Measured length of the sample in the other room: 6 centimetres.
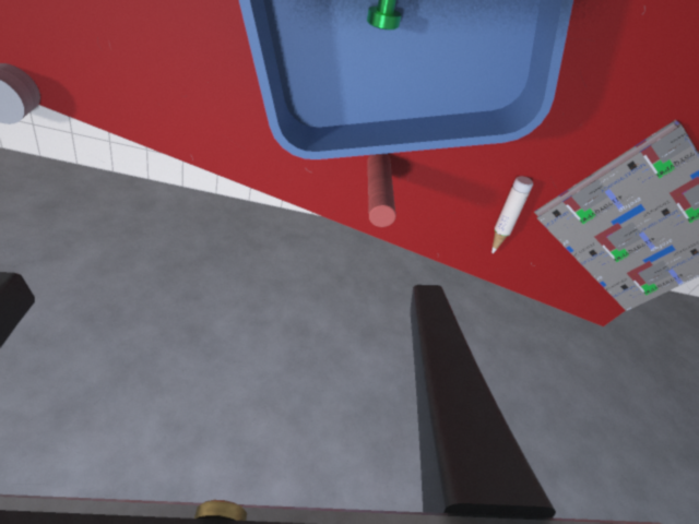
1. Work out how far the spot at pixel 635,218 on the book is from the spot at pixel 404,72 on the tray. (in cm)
26.1 centimetres.
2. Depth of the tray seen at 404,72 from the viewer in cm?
34.6 centimetres.
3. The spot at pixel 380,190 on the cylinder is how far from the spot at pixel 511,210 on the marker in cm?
14.2 centimetres.
